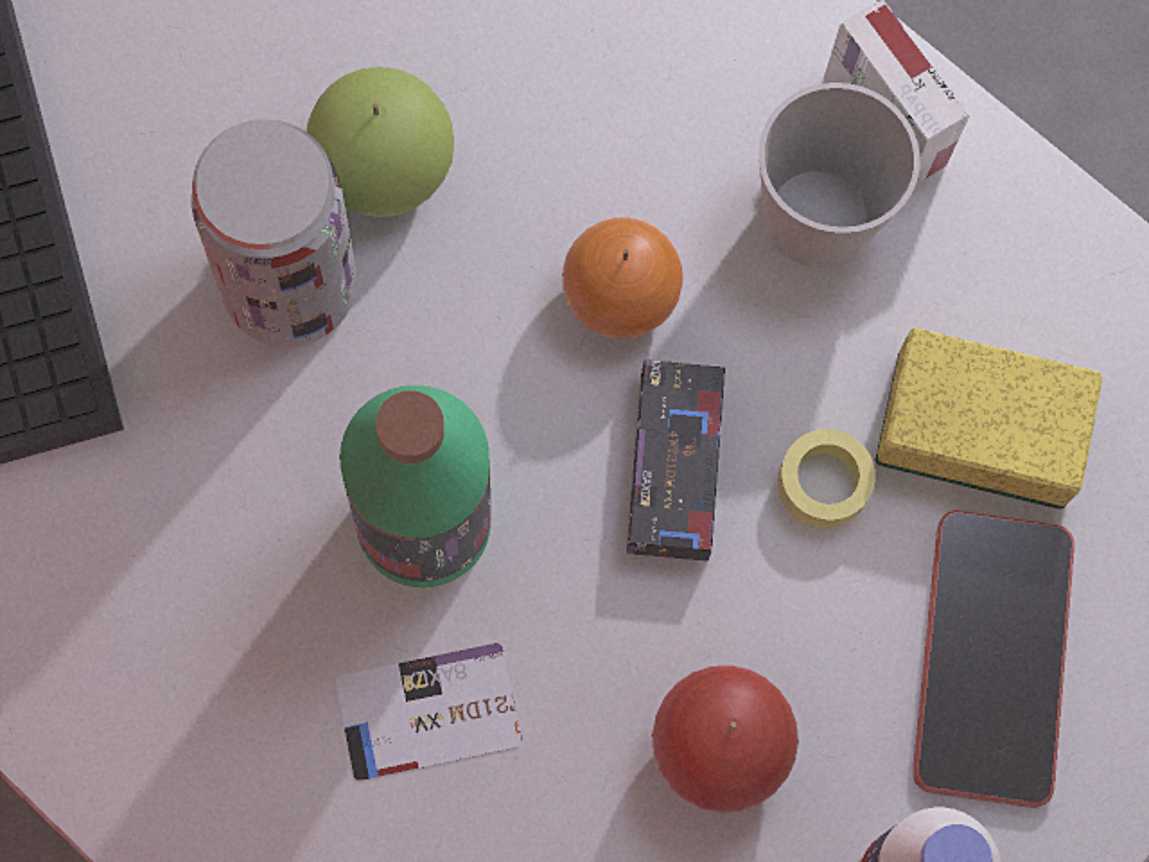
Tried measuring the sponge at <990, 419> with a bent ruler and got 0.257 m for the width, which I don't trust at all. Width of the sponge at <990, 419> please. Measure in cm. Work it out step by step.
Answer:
Depth ≈ 117.7 cm
Endpoints: (974, 487), (1006, 350)
Size in pixels = √((1006 − 974)² + (487 − 350)²) = 141 px
Focal length ≈ 2290 px
True size = depth × size in pixels ÷ focal length = 117.7 × 141 ÷ 2290 = 7.2 cm
